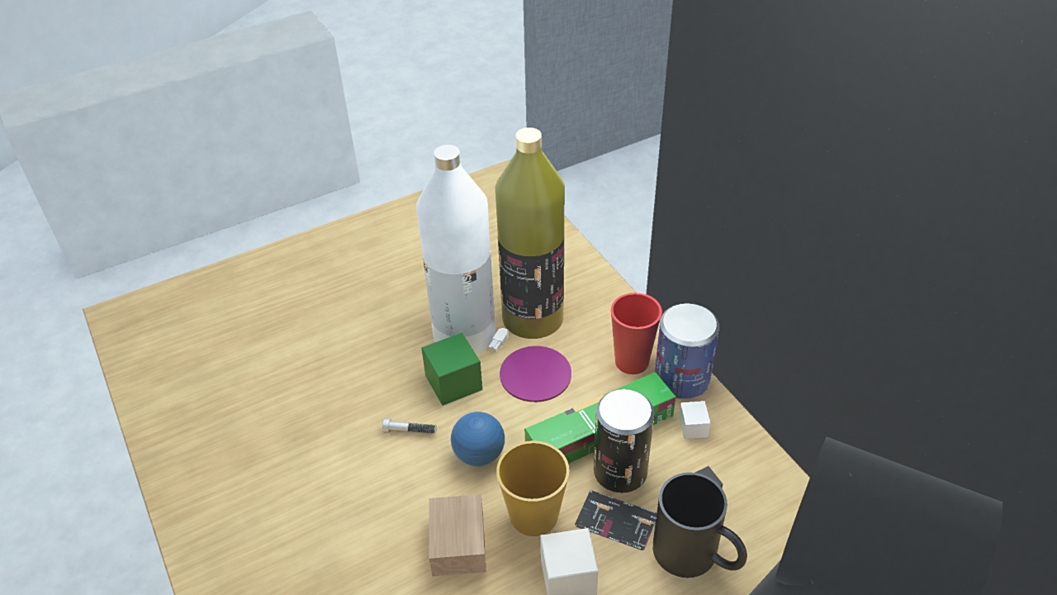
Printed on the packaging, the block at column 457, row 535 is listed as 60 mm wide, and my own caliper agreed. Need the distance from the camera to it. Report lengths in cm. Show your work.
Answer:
True size ~ 6.0 cm (your figure)
Edges: (430, 536), (483, 533)
Apparent size = sqrt((483 - 430)**2 + (536 - 533)**2) = 53 px
Focal length ~ 950 px
Depth = focal length * true size / apparent size = 950 * 6.0 / 53 = 107.5 cm
